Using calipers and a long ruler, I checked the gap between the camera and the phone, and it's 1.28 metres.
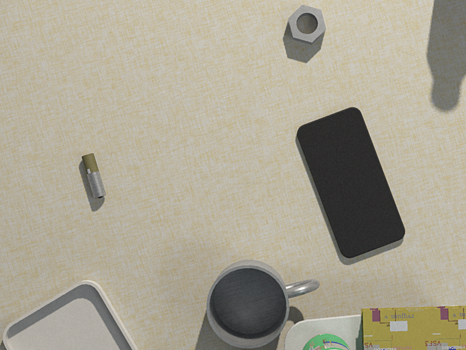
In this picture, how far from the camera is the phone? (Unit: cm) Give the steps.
Depth = 128.0 cm, as given
There's nothing to calculate: the depth is 128.0 cm.
